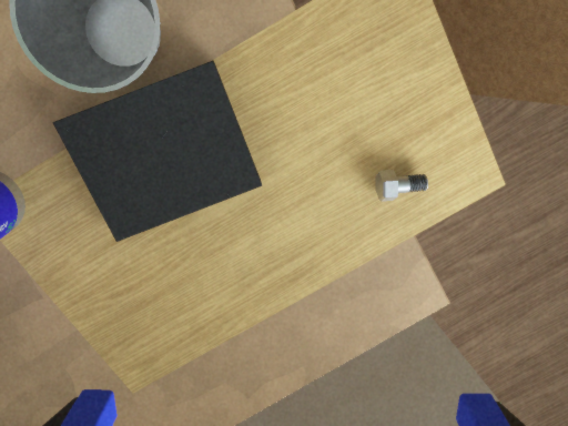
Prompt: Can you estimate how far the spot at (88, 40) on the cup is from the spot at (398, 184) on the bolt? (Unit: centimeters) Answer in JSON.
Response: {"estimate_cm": 27.8}

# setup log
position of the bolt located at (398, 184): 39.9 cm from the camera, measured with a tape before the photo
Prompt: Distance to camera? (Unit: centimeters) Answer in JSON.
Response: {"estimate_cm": 39.9}

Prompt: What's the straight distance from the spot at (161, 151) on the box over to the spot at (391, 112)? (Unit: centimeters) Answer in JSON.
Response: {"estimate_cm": 19.9}

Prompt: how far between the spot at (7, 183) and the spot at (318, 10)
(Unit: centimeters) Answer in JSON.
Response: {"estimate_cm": 28.9}

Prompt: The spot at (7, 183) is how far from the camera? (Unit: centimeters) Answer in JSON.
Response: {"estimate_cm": 36.9}

